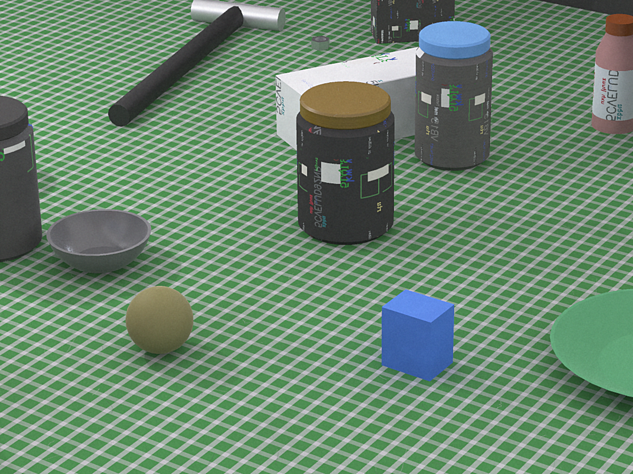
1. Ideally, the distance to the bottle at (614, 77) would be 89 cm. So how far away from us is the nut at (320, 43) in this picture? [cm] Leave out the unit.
214
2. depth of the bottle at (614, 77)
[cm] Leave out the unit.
189
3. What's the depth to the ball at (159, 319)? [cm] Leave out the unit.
150
